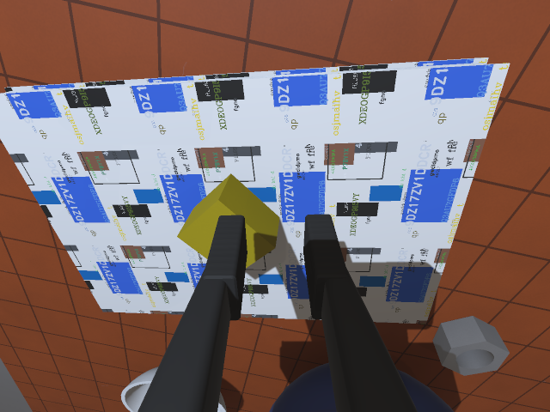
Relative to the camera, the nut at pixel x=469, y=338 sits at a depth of 17.3 cm.
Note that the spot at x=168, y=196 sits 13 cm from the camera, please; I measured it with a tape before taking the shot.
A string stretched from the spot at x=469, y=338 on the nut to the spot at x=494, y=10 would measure 15.6 cm.
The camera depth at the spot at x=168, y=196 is 13 cm.
